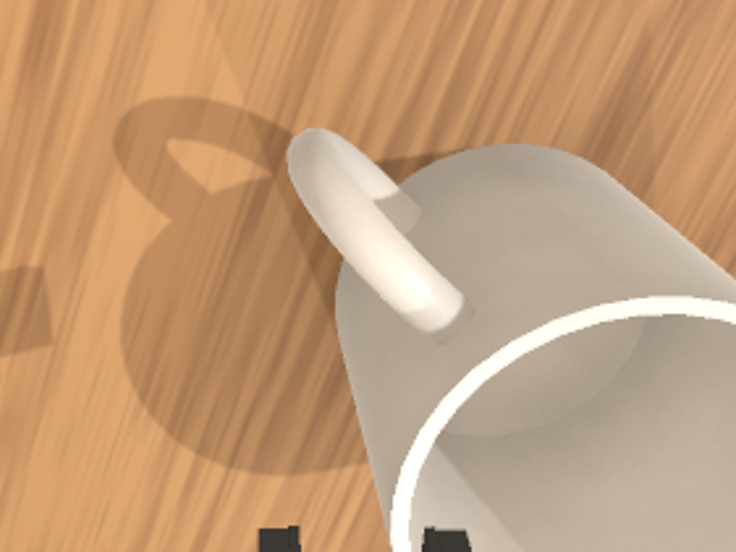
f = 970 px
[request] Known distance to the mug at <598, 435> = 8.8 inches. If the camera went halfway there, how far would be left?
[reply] 4.4 inches
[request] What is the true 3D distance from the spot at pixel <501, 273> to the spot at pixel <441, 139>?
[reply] 2.3 inches
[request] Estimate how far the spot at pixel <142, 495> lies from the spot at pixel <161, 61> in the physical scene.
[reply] 4.2 inches
